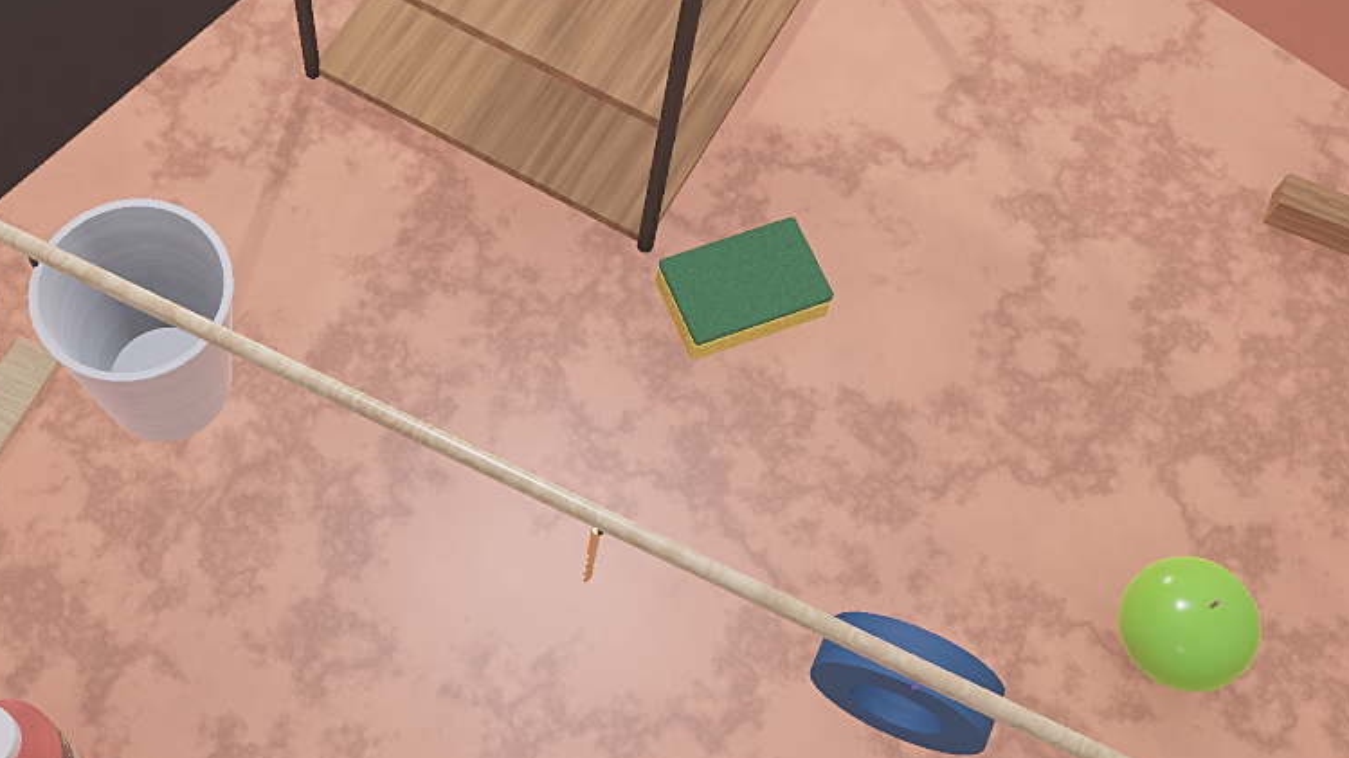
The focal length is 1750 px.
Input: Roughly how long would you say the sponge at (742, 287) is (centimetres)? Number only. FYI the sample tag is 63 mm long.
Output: 9.2
